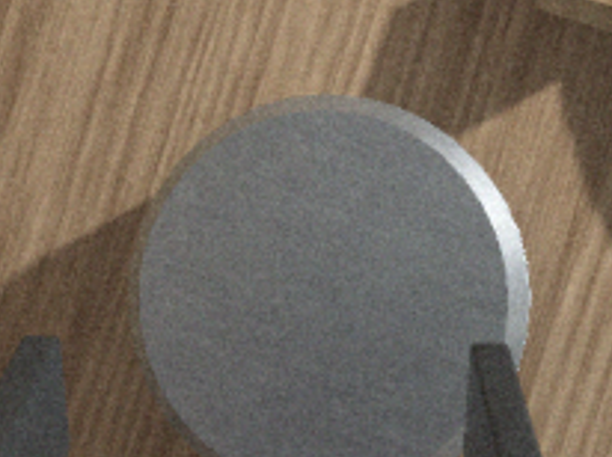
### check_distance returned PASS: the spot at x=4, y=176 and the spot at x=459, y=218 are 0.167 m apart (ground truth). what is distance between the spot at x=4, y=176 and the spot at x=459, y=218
0.167 m

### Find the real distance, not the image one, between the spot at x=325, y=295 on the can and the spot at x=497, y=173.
around 0.075 m

